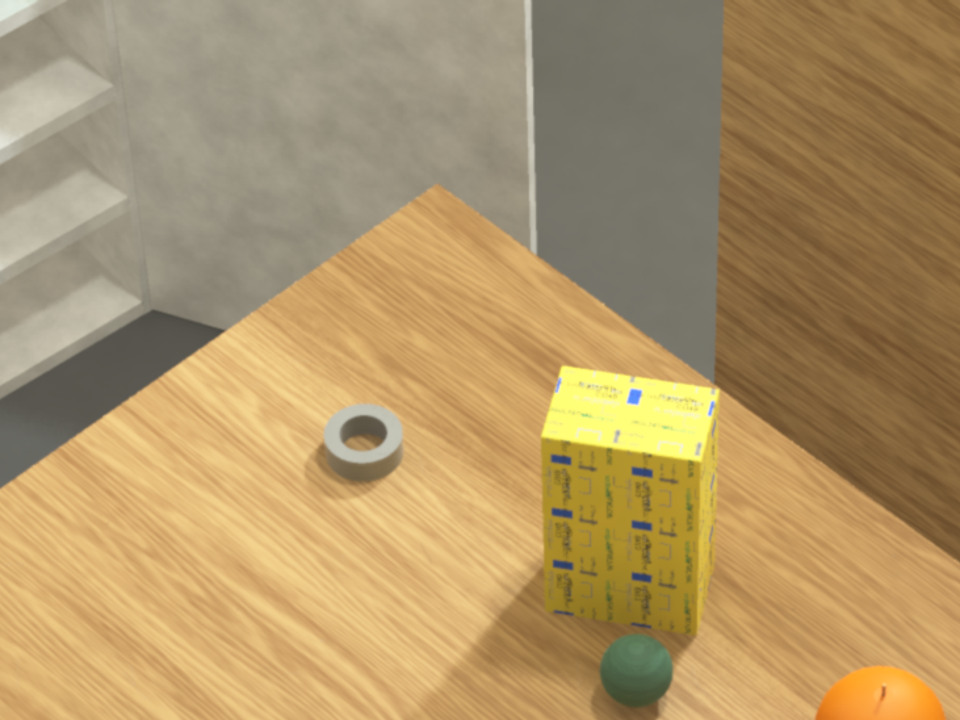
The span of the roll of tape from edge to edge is 0.05 m.
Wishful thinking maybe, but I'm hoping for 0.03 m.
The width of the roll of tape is 0.05 m.
